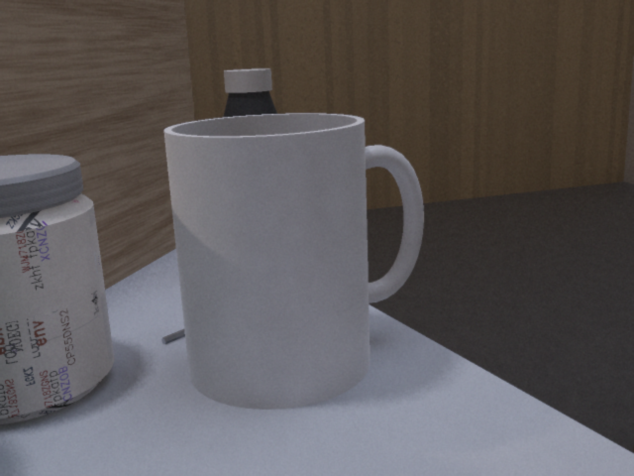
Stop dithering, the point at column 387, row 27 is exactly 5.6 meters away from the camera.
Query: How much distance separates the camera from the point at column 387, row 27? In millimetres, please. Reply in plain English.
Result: The camera is separated from the point at column 387, row 27 by 5600 millimetres.
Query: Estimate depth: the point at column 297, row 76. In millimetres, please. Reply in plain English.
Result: The camera is separated from the point at column 297, row 76 by 5501 millimetres.
